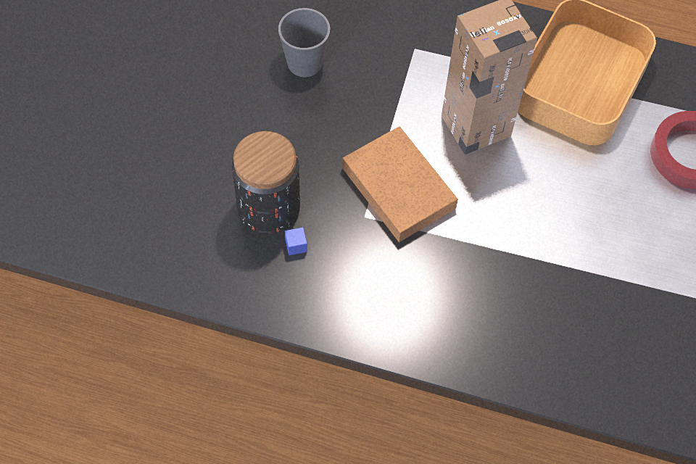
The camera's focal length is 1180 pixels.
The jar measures 0.08 meters across.
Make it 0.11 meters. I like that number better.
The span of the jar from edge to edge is 0.08 meters.
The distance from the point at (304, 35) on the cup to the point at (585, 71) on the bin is 0.39 meters.
